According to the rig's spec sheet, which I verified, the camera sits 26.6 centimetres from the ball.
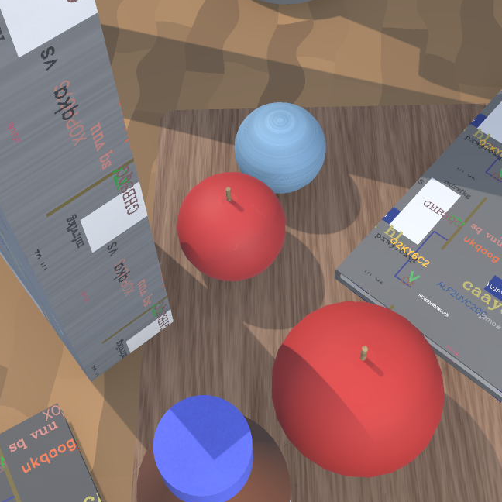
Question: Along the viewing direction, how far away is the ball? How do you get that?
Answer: Depth ≈ 26.6 cm (as stated)
Answer: 26.6 cm
